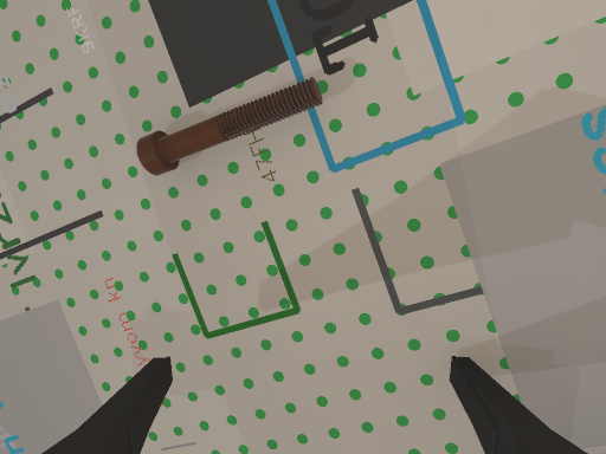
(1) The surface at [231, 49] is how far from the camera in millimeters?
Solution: 127 mm.
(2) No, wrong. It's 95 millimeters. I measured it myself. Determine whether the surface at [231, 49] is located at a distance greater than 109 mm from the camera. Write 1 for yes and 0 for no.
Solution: 0
